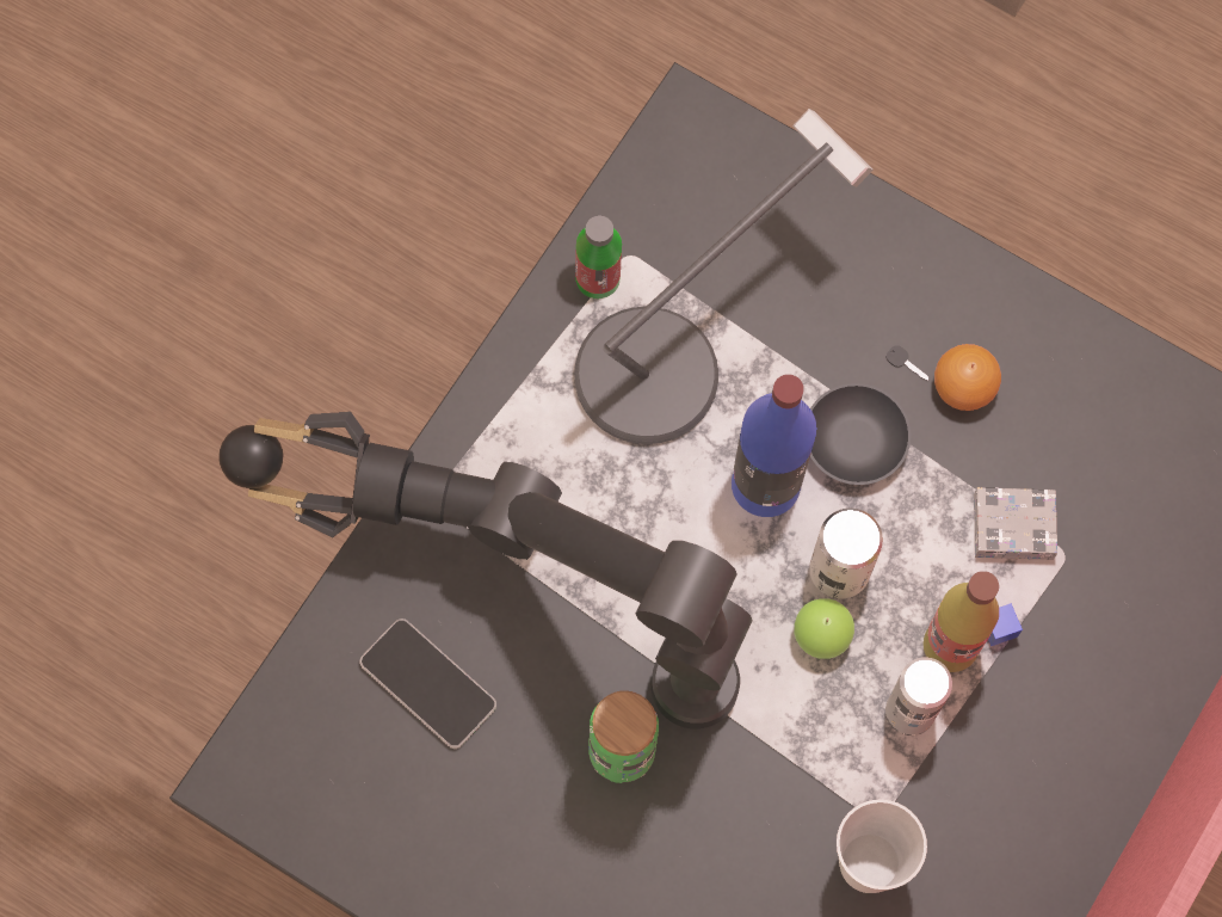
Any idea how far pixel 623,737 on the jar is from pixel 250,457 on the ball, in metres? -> 0.48 m.
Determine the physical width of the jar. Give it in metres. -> 0.07 m.
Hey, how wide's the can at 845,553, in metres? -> 0.06 m.
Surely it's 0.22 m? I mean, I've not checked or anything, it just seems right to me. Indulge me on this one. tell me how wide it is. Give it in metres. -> 0.06 m.
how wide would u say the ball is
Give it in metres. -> 0.07 m.
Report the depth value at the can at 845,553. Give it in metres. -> 2.69 m.
